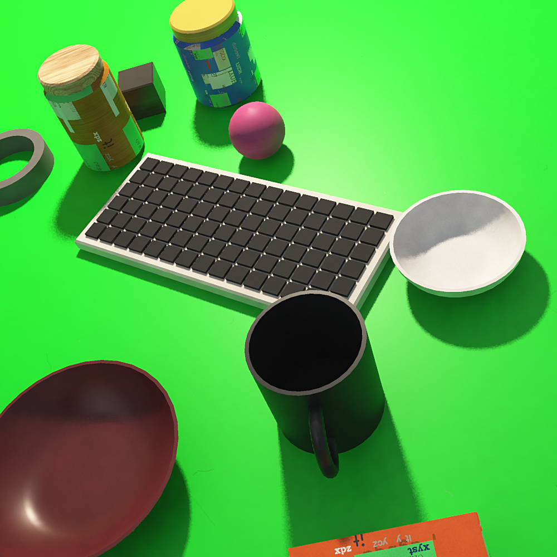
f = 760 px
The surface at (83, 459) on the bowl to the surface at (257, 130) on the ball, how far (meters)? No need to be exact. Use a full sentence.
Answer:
Between the surface at (83, 459) on the bowl and the surface at (257, 130) on the ball, the distance is 0.34 meters.
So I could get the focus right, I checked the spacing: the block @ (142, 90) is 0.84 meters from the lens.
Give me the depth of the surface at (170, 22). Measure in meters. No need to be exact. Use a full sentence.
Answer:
Seen from the camera, the surface at (170, 22) lies at a depth of 0.79 meters.
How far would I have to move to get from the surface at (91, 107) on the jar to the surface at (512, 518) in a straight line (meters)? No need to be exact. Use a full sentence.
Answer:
Measured point to point, the surface at (91, 107) on the jar and the surface at (512, 518) are 0.54 meters apart.
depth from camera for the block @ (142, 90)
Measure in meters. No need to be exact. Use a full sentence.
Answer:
The block @ (142, 90) has a depth from the camera of 0.84 meters.
